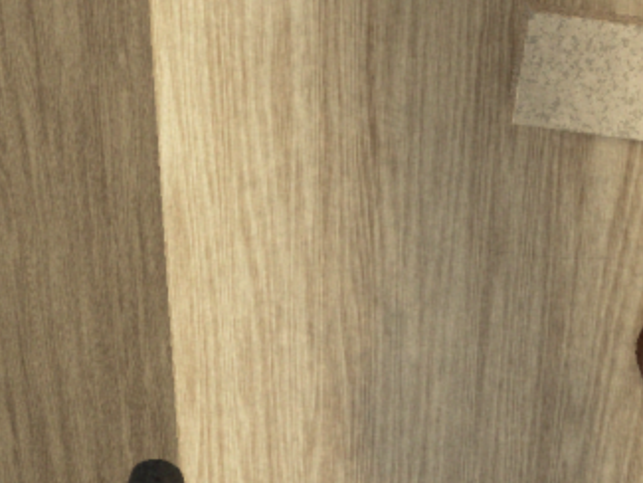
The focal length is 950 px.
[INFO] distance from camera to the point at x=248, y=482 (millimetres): 493
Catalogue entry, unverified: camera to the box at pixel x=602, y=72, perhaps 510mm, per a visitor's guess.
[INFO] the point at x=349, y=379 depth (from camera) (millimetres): 464
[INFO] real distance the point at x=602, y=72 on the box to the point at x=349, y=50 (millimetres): 108
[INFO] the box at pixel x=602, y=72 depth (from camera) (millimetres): 364
